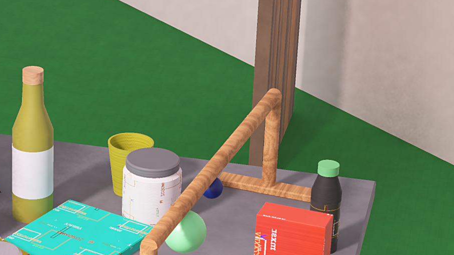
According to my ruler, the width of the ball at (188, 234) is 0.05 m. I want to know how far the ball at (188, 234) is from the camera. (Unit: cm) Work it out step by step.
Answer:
Real span = 5.0 cm (given)
Edges: (176, 251), (202, 219)
Span in the image = sqrt((202 - 176)^2 + (251 - 219)^2) = 41 px
Focal length ≈ 1670 px
Depth = focal length * real span / span in the image = 1670 * 5.0 / 41 = 203.7 cm
